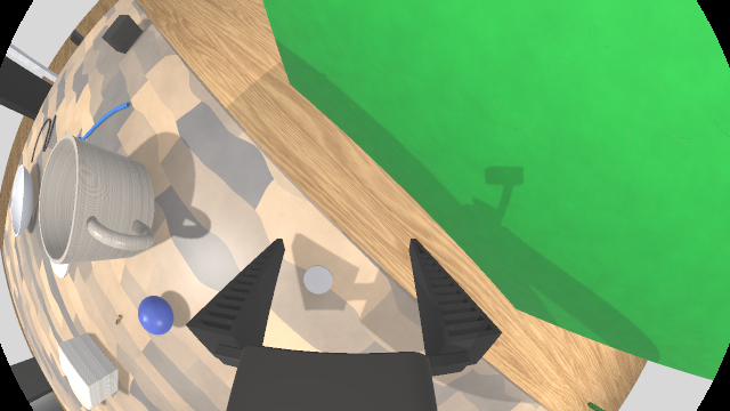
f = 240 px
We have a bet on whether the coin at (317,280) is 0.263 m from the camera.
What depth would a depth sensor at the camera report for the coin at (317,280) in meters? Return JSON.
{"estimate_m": 0.156}
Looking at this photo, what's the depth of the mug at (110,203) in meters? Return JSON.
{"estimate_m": 0.099}
